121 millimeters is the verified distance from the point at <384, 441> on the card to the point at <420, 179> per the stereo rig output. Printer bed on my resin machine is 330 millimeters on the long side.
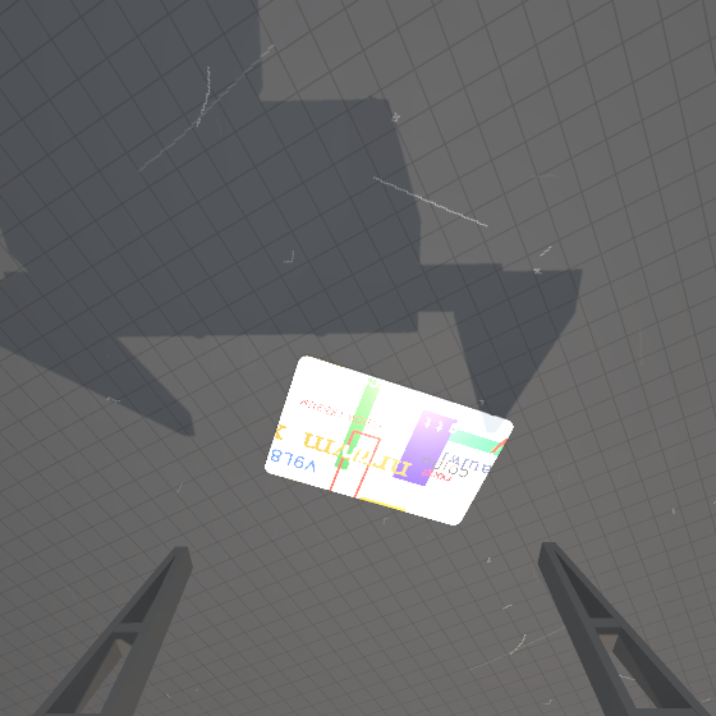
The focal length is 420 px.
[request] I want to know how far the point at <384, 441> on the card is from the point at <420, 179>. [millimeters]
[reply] 121
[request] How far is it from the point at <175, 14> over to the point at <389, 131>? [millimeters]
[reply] 84
